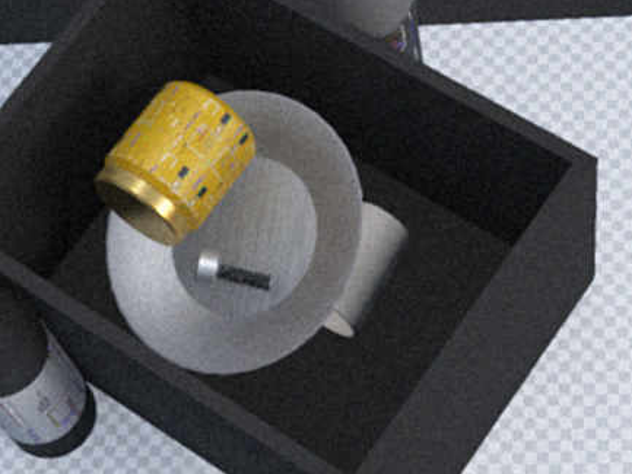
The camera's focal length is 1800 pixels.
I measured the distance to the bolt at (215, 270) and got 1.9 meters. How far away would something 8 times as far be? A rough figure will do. 15.2 meters
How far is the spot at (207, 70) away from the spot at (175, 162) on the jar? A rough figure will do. 0.4 meters
